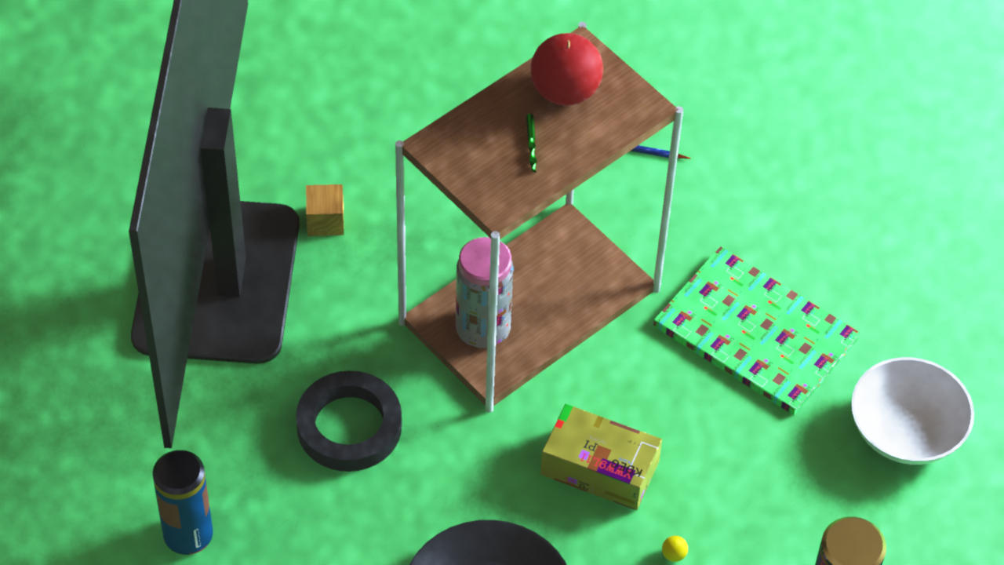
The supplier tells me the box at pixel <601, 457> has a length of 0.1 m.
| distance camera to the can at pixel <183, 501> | 2.18 m |
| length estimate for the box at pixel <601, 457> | 0.1 m |
